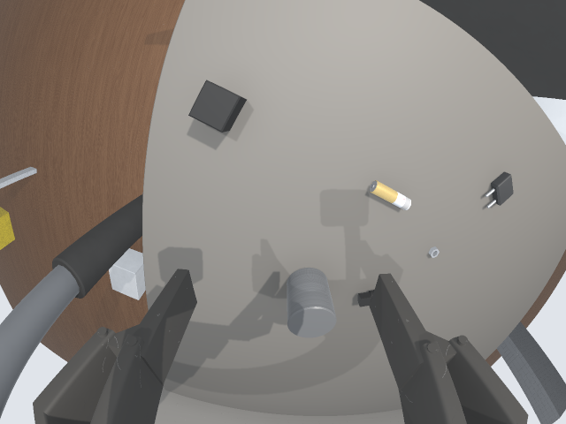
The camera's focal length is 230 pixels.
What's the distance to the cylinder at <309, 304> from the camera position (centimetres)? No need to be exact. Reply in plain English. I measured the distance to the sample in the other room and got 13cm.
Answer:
Somewhere near 22cm.
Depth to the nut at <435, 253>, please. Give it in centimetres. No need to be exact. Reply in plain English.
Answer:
Around 27cm.
